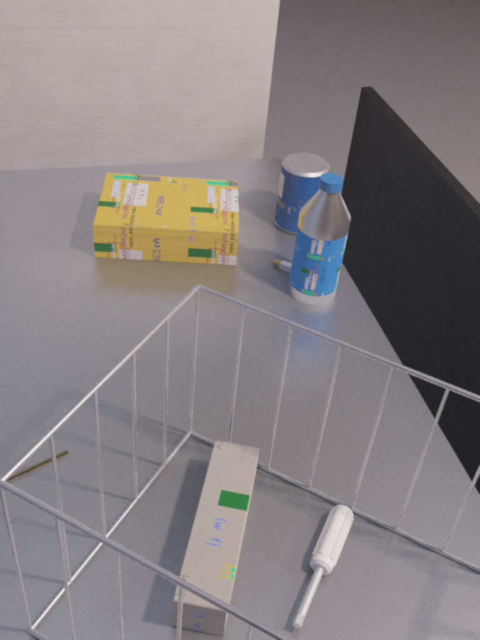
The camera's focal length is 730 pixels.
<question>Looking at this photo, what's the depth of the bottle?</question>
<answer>approx. 966 millimeters</answer>
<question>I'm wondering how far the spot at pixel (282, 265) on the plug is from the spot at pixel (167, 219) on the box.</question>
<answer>approx. 181 millimeters</answer>
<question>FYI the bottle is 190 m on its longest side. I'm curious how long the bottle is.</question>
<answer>About 187 millimeters, going by the photo. Is 190 m a typo?</answer>
